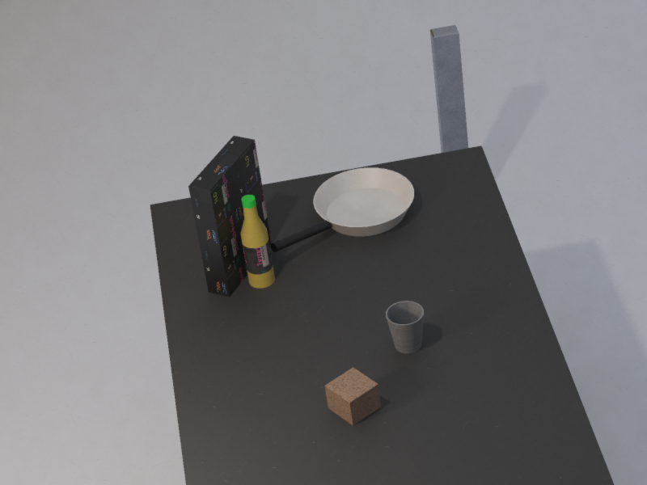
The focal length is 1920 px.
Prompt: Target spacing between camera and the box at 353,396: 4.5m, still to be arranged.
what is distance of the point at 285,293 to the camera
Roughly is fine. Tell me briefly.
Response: 4.3m or so.

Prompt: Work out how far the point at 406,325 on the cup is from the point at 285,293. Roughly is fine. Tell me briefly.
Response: Around 0.4m, point to point.

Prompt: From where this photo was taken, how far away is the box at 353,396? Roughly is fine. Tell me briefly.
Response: Estimated at 3.9m.

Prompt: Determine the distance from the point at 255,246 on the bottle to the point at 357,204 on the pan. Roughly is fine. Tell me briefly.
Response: approx 0.4m

